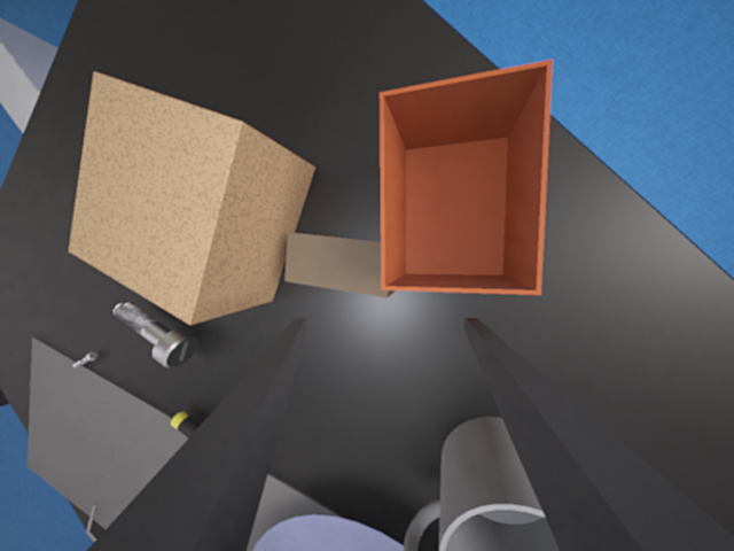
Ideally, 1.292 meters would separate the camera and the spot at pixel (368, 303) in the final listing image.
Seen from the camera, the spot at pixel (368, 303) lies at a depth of 0.23 meters.
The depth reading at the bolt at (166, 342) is 0.261 meters.
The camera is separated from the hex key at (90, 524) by 0.381 meters.
